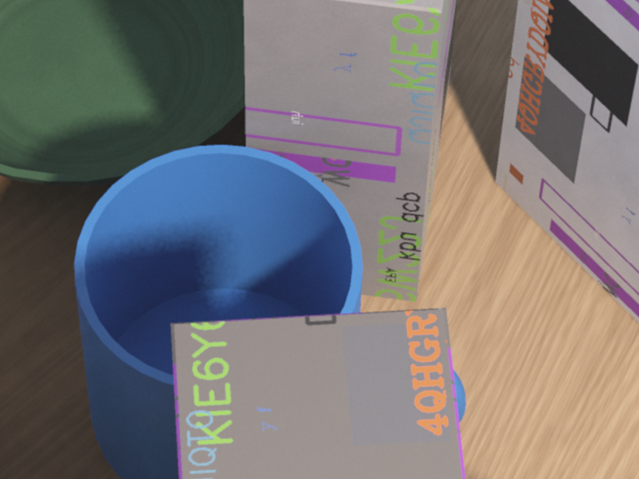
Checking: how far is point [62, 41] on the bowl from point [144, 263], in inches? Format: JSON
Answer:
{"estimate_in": 4.6}
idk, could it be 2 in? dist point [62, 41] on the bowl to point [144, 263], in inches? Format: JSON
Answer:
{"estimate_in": 4.6}
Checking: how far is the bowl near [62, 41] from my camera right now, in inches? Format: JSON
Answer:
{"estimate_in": 37.9}
